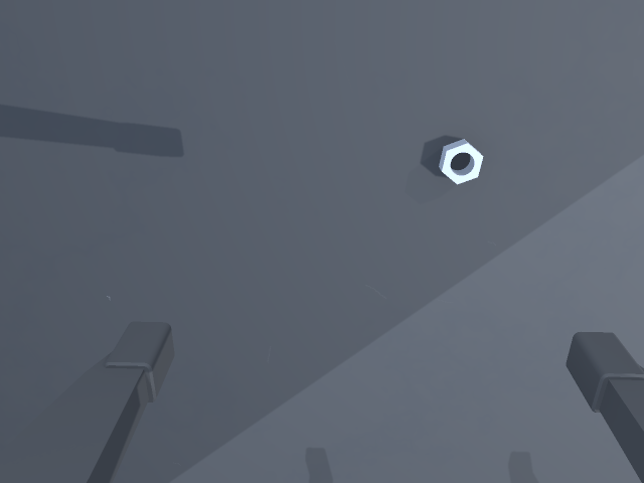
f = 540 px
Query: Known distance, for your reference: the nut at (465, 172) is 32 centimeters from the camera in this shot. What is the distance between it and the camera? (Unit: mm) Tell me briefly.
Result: 320 mm from the camera.
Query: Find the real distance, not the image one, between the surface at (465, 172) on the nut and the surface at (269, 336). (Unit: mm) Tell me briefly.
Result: I get 172 mm.
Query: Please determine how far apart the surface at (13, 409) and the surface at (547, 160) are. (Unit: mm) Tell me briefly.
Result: Straight line: 417 mm.
